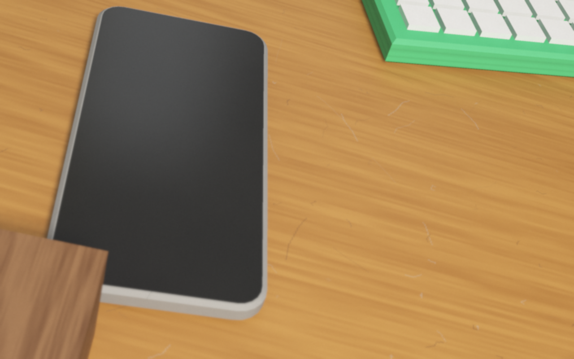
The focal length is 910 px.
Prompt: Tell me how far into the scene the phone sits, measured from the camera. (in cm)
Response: approximately 33.3 centimeters

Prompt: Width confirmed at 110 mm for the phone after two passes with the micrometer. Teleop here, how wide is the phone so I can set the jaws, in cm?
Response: 11 centimeters

